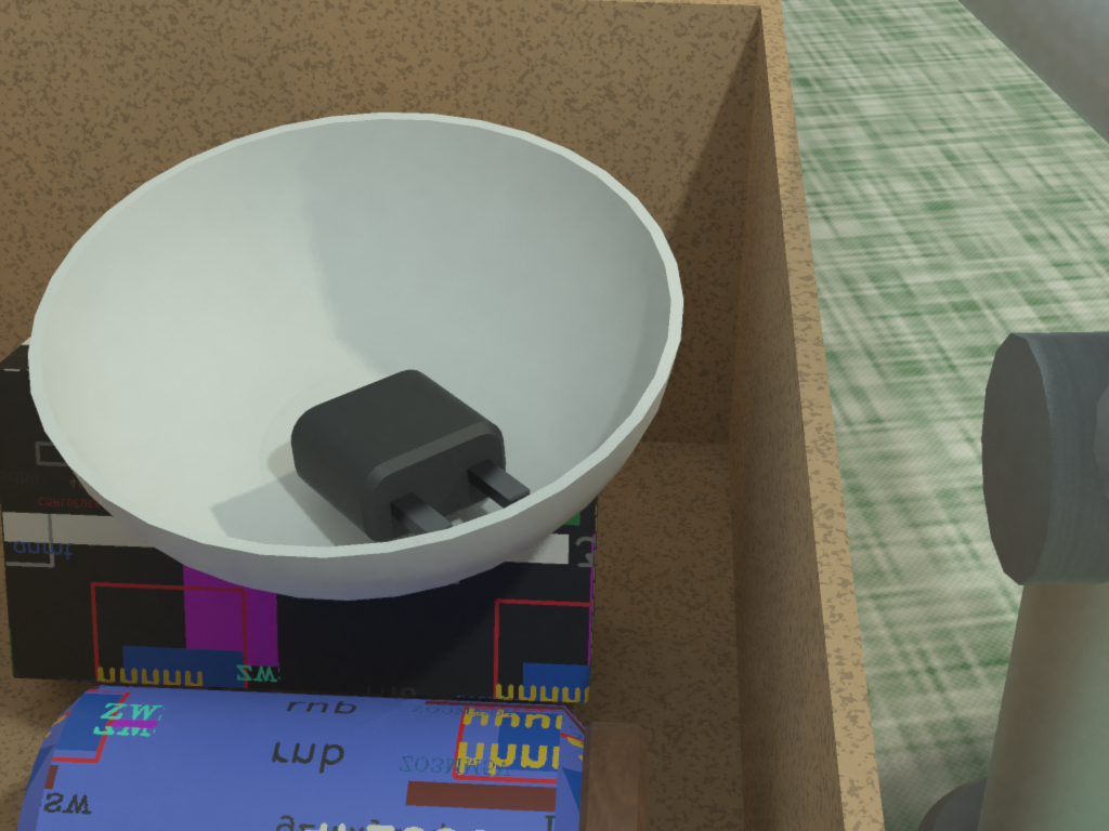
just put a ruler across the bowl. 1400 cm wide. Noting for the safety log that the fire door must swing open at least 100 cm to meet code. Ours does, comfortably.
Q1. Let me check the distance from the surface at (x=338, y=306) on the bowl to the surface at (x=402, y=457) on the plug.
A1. 8.9 cm

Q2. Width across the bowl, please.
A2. 1400 cm can't be right. It looks like about 15.4 cm.

